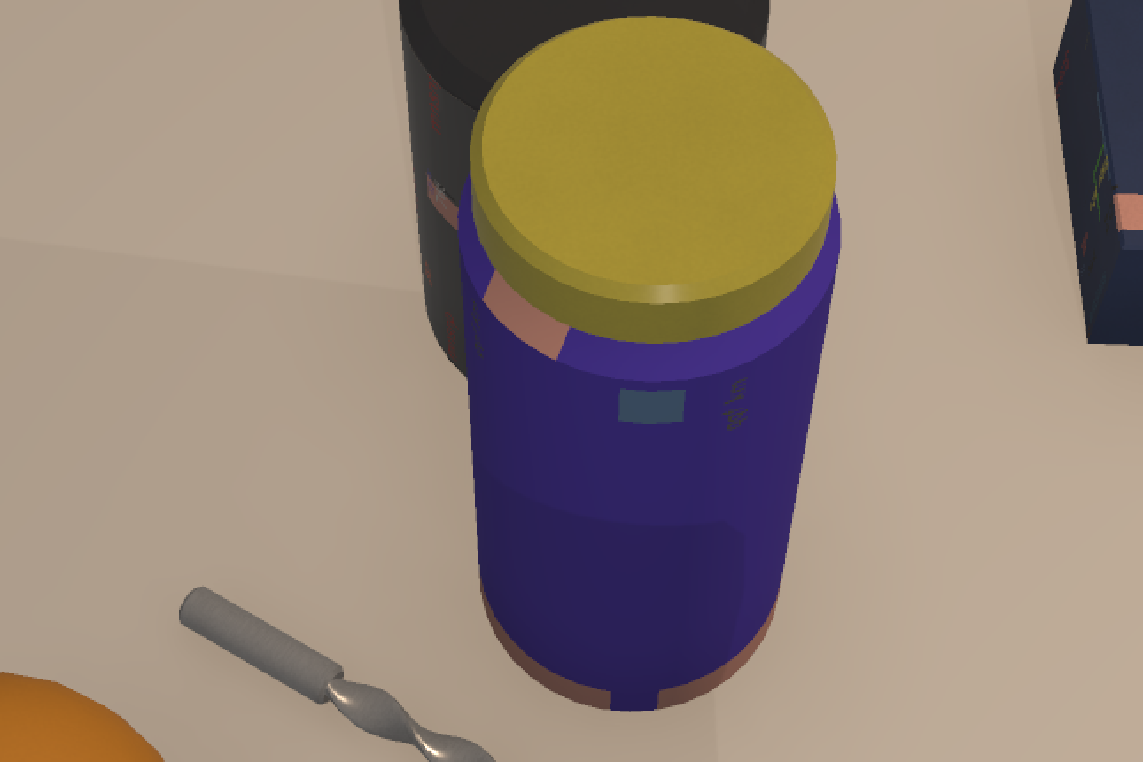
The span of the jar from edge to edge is 6.1 cm.
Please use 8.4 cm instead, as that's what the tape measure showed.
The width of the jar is 8.4 cm.
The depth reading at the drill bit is 58.9 cm.
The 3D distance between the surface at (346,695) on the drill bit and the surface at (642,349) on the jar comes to 19.2 cm.
